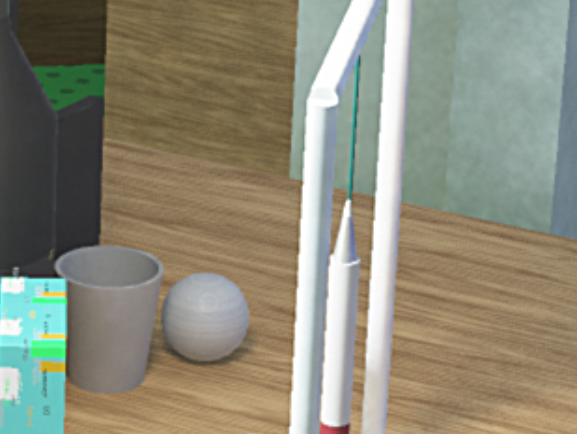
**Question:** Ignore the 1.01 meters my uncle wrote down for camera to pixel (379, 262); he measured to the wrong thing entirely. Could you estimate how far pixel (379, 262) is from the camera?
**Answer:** 2.11 meters

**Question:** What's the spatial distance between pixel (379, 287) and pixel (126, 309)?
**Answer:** 0.19 meters

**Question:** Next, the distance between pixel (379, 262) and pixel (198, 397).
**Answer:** 0.21 meters

